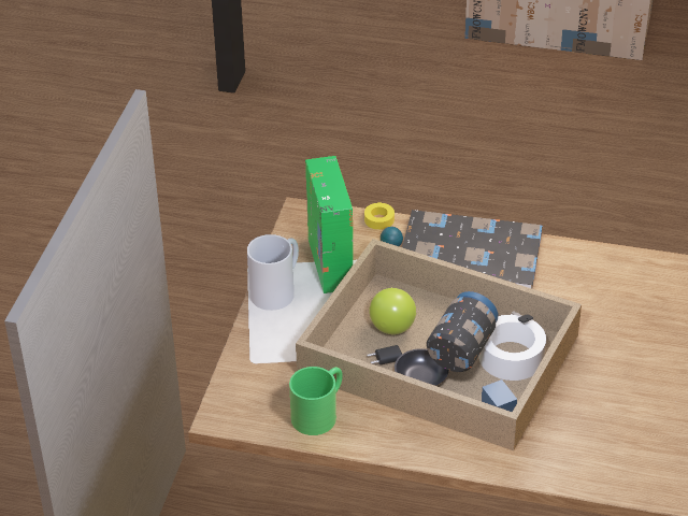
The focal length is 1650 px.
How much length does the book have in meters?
0.25

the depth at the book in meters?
3.05

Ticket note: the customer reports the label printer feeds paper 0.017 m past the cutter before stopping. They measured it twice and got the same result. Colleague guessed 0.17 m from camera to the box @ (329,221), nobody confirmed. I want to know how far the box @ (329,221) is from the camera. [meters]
2.88

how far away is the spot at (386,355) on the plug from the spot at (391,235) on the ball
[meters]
0.3

